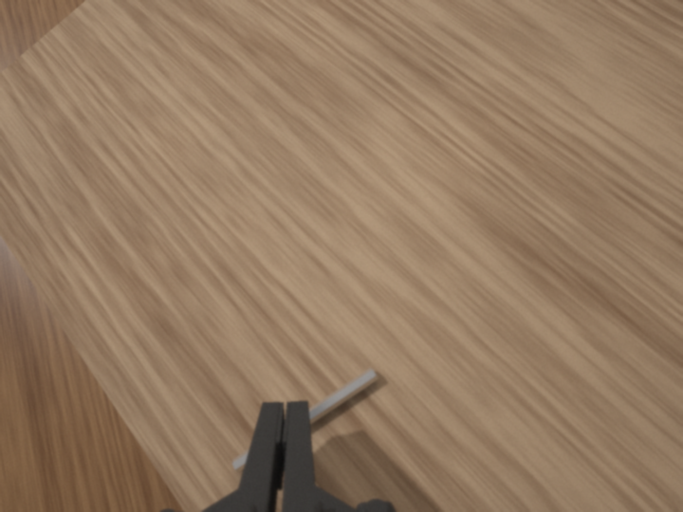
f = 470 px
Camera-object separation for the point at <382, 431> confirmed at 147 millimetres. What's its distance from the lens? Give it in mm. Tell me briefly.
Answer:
Depth: 147 millimetres.
